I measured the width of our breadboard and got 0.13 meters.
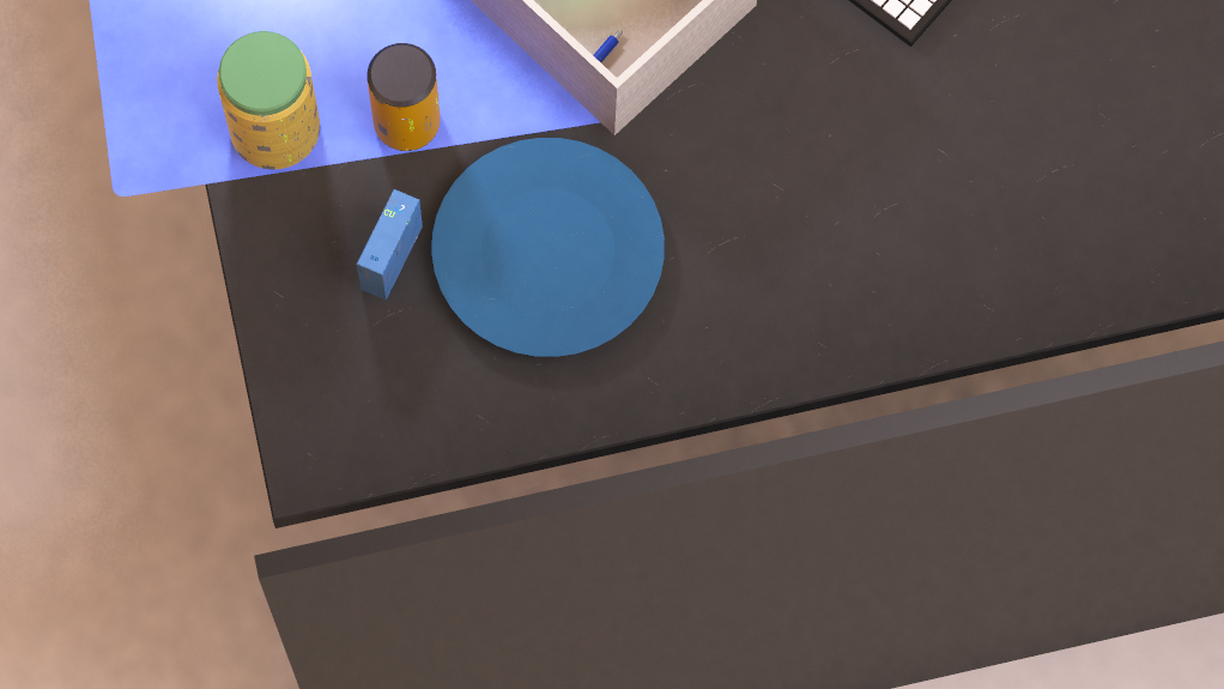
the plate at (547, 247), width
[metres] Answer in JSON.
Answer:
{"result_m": 0.22}
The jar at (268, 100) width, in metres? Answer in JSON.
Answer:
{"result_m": 0.09}
